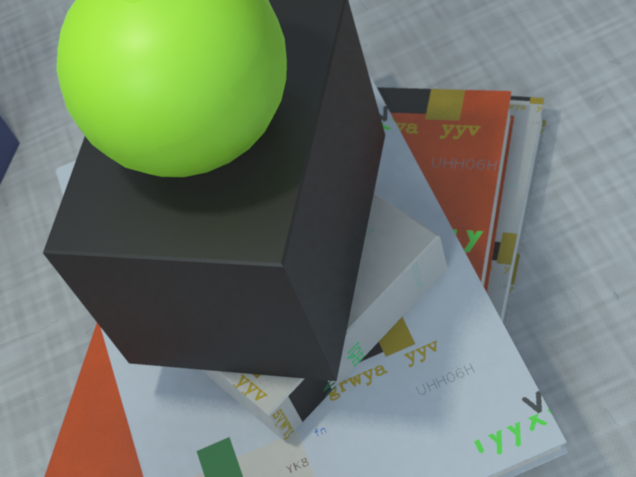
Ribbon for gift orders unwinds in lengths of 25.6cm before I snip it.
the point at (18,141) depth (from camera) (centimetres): 59.8
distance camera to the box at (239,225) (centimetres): 35.4
